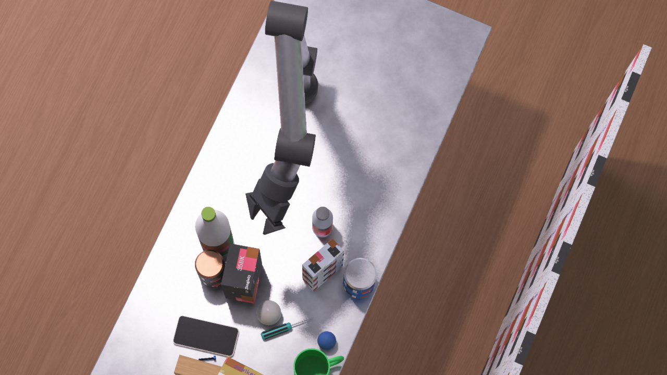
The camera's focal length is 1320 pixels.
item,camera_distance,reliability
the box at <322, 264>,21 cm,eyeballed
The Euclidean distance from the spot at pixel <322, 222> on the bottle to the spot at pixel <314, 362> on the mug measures 32 cm.
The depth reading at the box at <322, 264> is 291 cm.
